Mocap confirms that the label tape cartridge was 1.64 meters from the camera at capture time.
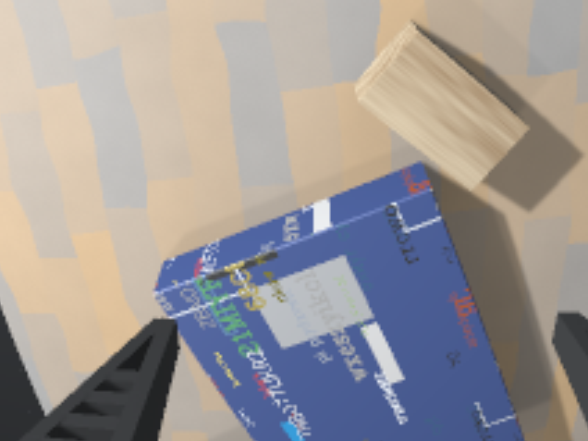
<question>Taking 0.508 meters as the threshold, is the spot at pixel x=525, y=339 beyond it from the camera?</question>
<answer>No</answer>
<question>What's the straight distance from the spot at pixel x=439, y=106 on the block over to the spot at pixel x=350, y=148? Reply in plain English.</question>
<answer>Approximately 0.048 meters.</answer>
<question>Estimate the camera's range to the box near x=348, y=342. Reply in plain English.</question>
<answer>The camera is 0.298 meters from the box near x=348, y=342.</answer>
